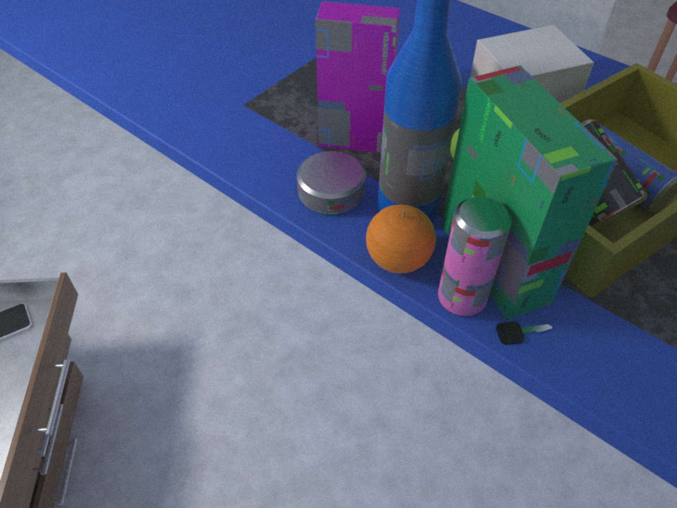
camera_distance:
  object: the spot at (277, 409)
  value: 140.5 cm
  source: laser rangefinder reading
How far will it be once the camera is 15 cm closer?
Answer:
125.5 cm
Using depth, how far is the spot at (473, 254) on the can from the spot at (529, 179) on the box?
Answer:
7.7 cm
